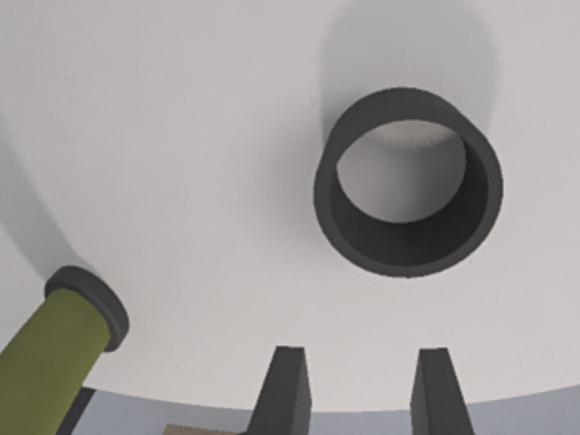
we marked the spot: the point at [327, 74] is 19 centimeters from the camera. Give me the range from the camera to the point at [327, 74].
19 centimeters
